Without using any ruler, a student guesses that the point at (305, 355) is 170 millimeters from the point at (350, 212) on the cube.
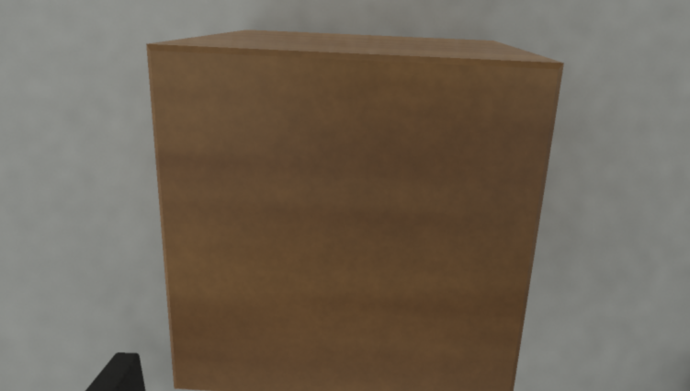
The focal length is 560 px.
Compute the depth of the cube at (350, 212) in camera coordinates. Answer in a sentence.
It's 58 millimeters away.

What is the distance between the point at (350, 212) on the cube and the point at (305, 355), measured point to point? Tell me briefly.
About 18 millimeters apart.

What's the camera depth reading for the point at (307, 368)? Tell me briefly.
Somewhere near 64 millimeters.

